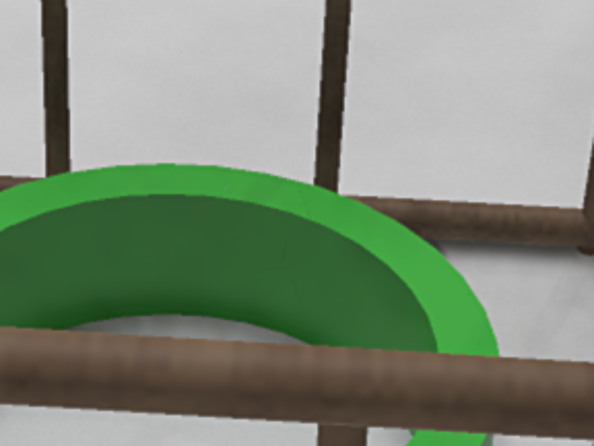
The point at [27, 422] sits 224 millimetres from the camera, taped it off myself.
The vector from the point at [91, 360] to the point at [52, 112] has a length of 128 millimetres.
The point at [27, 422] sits 224 millimetres from the camera.
